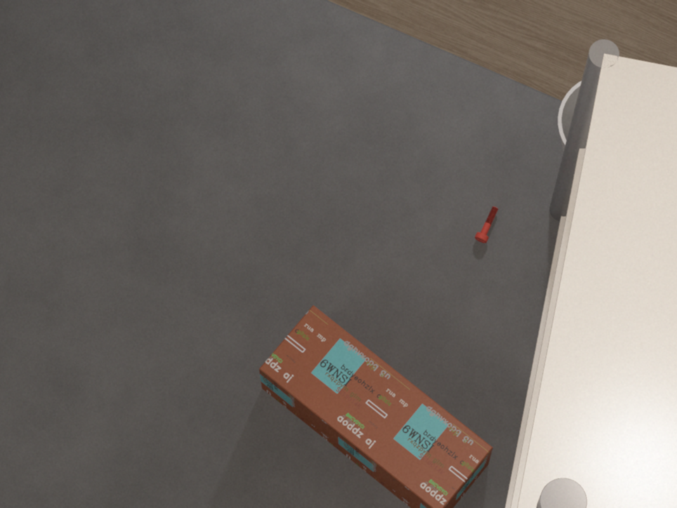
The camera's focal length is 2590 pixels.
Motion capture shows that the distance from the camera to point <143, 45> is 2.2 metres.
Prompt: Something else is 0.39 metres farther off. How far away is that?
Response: 2.59 metres

